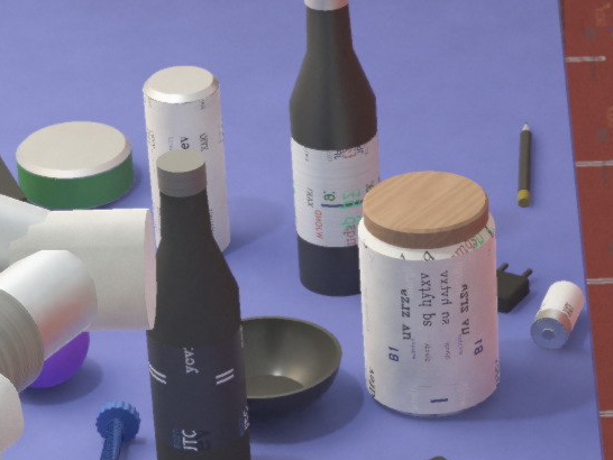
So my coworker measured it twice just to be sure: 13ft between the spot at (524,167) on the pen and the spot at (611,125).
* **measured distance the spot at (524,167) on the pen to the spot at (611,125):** 13ft.
